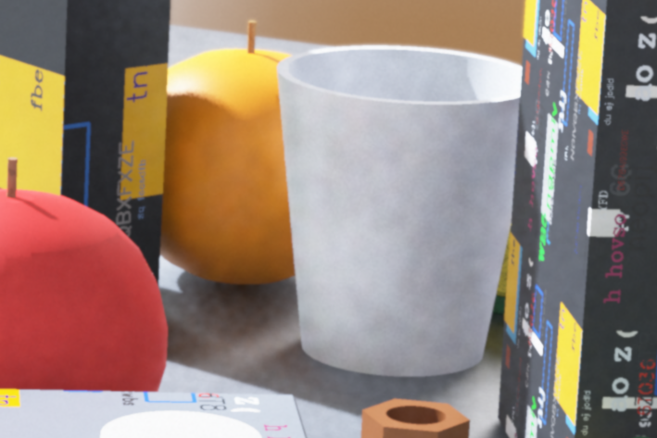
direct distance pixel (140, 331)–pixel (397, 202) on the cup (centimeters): 14
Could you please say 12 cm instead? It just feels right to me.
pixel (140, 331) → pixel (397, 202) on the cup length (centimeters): 14
